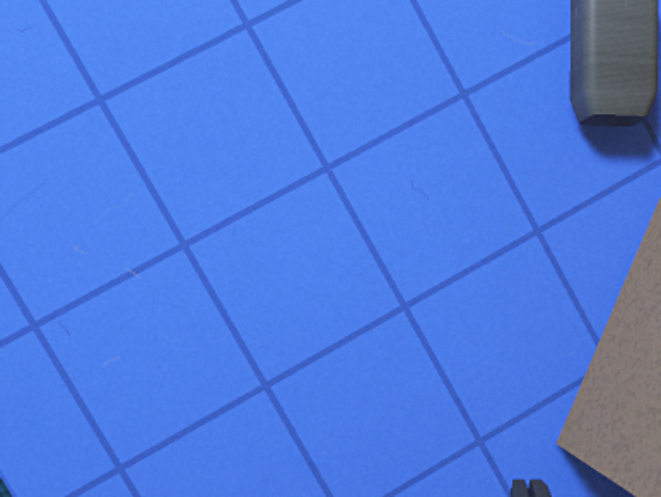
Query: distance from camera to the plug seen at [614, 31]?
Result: 15 cm.
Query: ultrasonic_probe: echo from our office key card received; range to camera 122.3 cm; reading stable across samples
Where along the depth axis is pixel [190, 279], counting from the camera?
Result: 15.8 cm.
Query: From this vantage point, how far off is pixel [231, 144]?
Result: 16.1 cm.
